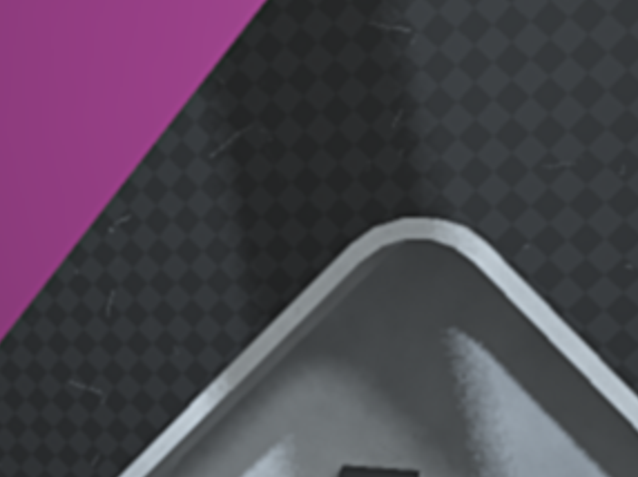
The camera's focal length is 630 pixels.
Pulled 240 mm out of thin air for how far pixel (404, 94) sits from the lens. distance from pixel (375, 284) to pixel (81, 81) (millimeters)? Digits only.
1089
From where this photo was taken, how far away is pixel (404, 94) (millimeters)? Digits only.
277
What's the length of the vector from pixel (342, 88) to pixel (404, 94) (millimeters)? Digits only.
27
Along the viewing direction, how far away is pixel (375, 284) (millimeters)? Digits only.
278
